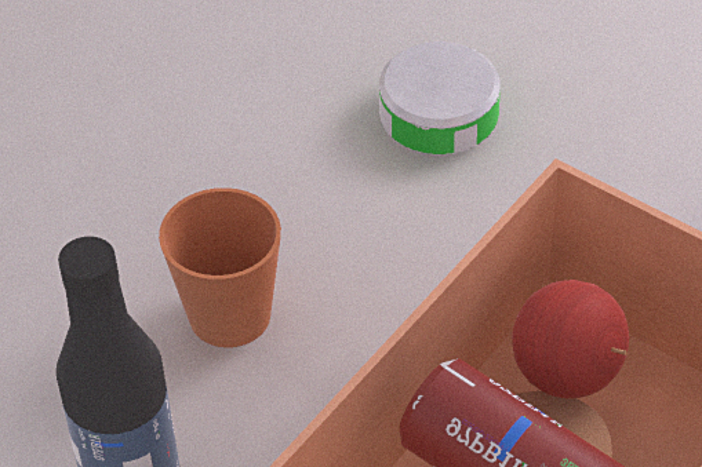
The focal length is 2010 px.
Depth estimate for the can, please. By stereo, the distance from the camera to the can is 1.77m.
1.77m
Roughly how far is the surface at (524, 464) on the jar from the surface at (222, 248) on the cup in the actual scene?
0.39m
